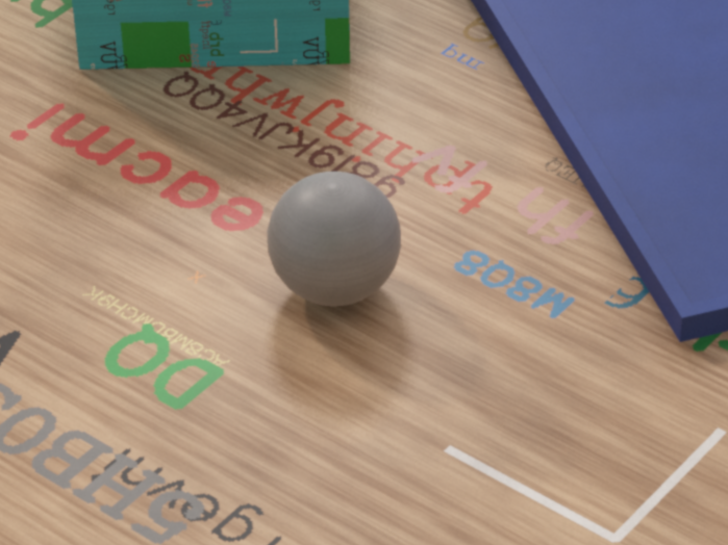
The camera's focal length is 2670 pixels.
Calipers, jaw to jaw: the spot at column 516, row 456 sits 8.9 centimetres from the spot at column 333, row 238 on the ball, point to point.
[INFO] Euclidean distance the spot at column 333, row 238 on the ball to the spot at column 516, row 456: 8.9 centimetres.
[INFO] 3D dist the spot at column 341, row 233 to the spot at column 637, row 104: 15.2 centimetres.
